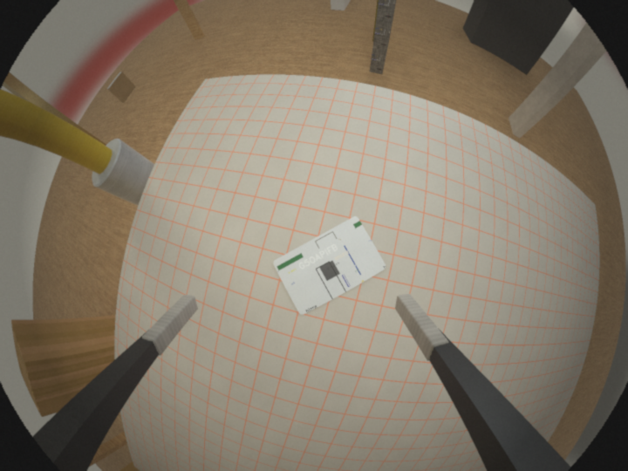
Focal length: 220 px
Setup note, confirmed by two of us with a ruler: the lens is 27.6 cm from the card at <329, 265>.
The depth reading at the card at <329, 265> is 27.6 cm.
